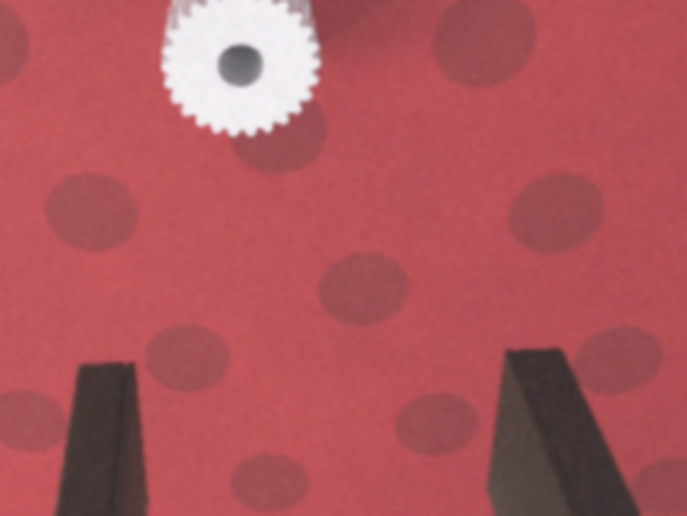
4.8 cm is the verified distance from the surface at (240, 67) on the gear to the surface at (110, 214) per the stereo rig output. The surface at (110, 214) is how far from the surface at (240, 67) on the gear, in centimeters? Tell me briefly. Straight line: 4.8 cm.
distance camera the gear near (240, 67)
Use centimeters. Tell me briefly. The camera is 17.1 cm from the gear near (240, 67).
